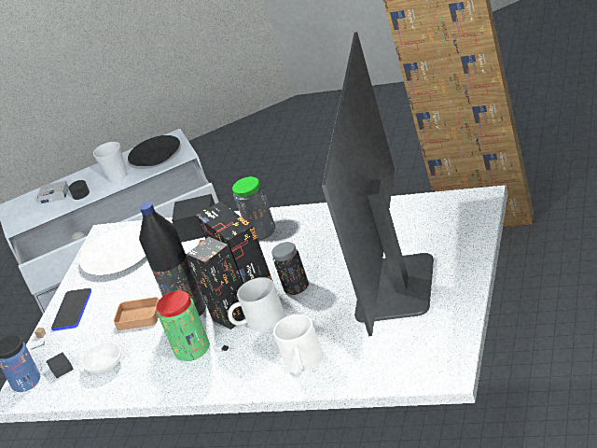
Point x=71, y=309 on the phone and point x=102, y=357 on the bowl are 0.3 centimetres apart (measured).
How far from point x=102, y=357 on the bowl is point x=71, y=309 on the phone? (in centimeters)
It looks closer to 24 centimetres, so I'd double-check that 0.3 centimetres.

